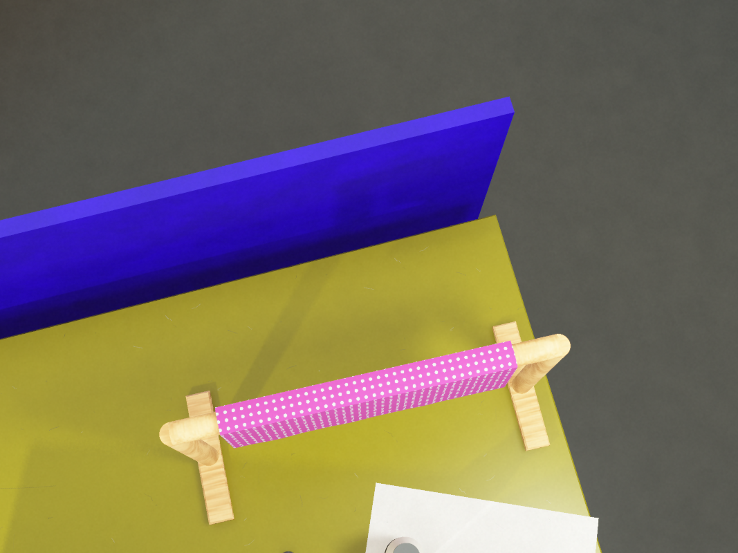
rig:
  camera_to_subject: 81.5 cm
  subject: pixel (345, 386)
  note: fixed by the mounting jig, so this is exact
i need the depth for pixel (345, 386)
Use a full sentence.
The depth of pixel (345, 386) is 81.5 cm.
